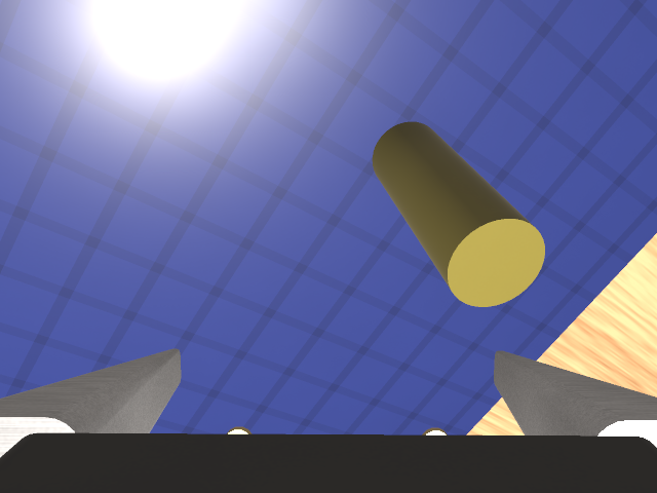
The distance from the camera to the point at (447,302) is 28.5cm.
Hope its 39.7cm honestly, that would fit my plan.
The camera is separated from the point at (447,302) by 28.5cm.
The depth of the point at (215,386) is 28.5cm.
